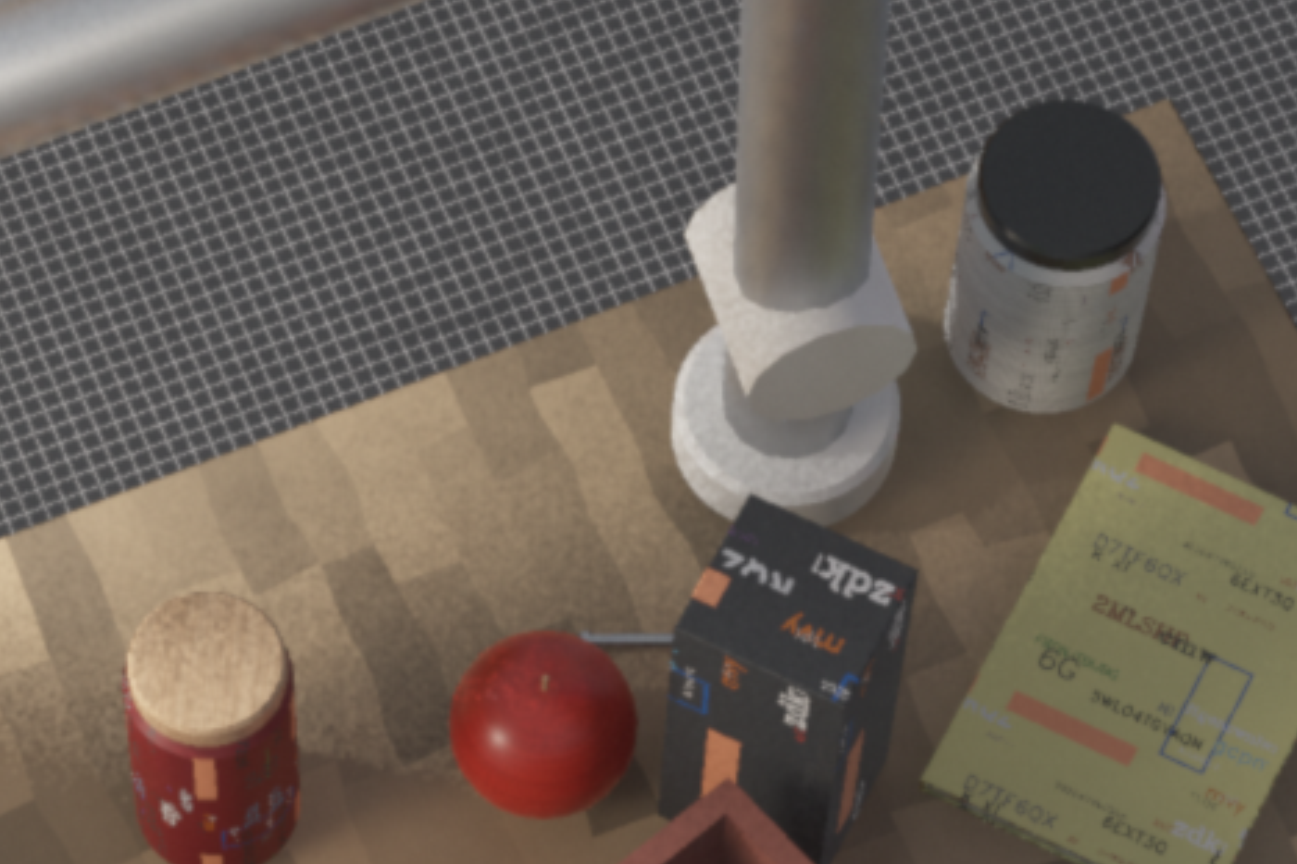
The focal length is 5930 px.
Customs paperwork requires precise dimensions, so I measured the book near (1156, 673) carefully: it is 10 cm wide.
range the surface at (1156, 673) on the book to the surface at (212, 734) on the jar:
33 cm
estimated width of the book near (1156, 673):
10 cm
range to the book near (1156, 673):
193 cm
